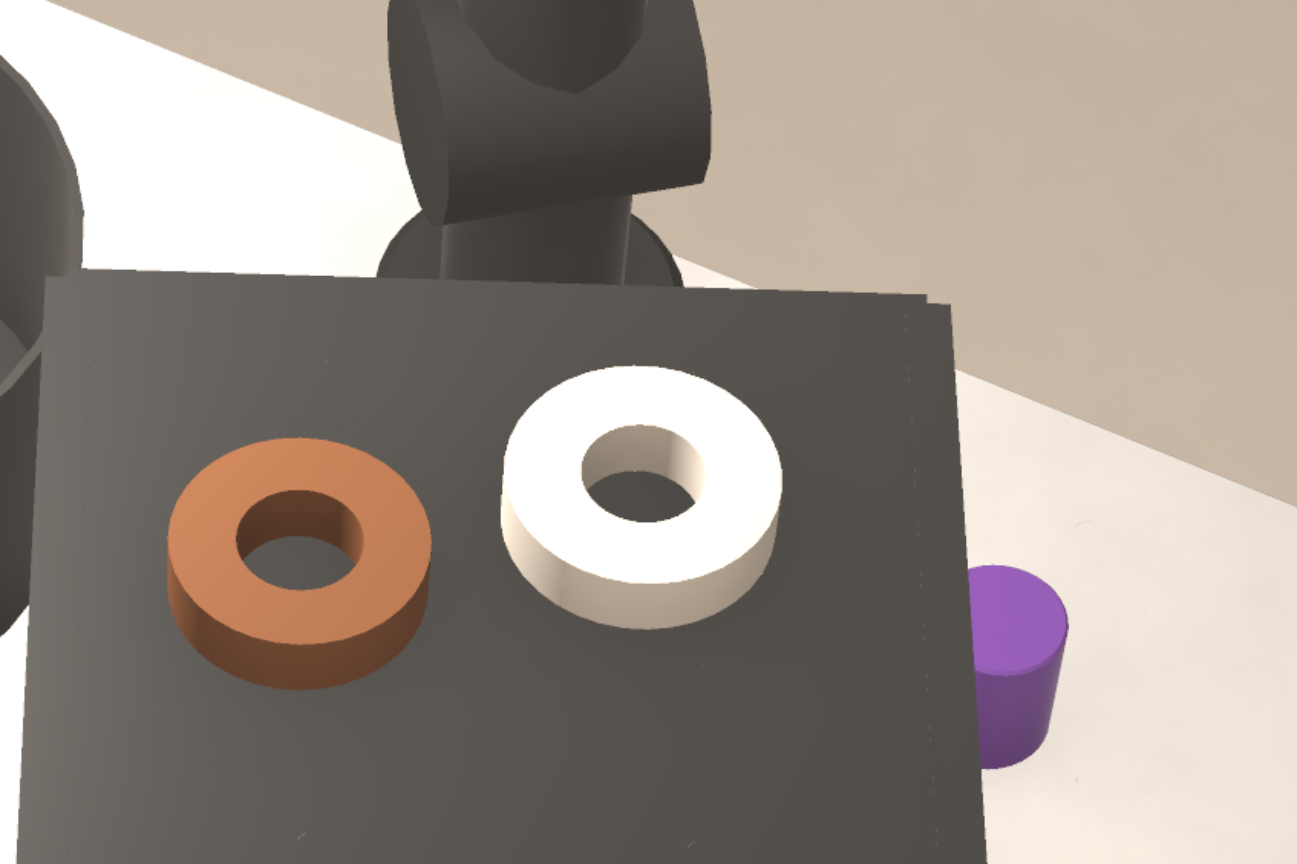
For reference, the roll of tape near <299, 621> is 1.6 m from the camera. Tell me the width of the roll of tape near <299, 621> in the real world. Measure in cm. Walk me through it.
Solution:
Distance from the camera: about 160.0 cm (your figure)
Edges: (167, 555), (430, 572)
Span in pixels = sqrt((430 - 167)^2 + (572 - 555)^2) = 264 px
Focal length: about 6170 px
Actual span = distance from the camera * span in pixels / focal length = 160.0 * 264 / 6170 = 6.8 cm
